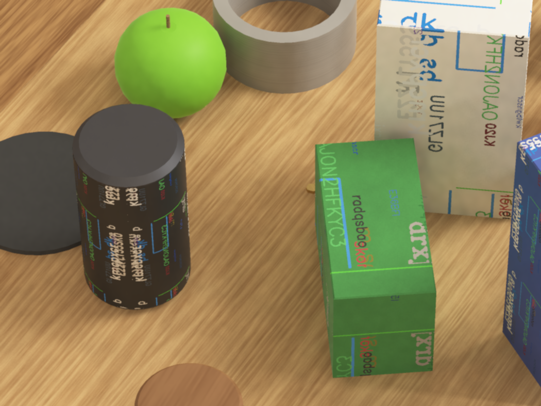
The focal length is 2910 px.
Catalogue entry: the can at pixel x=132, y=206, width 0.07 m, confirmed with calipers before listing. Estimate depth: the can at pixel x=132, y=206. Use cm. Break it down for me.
Actual size ≈ 7.0 cm (from the question)
Edge pixels: (77, 209), (187, 203)
Apparent size = √((187 - 77)² + (209 - 203)²) = 110 px
Depth = focal length · actual size / apparent size = 2910 · 7.0 / 110 = 185.2 cm
